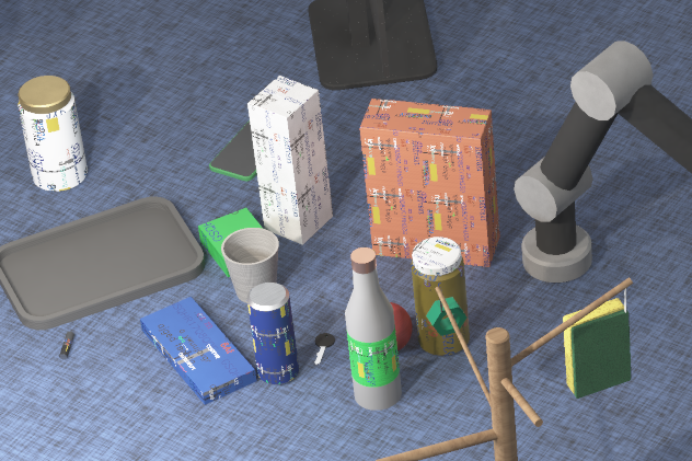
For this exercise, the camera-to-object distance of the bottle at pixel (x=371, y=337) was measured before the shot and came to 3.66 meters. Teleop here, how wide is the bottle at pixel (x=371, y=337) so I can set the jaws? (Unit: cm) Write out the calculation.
Depth = 366.0 cm (given)
Edges: (347, 331), (394, 326)
Apparent size = √((394 - 347)² + (331 - 326)²) = 47 px
Focal length ≈ 2970 px
Real size = depth · apparent size / focal length = 366.0 · 47 / 2970 = 5.8 cm
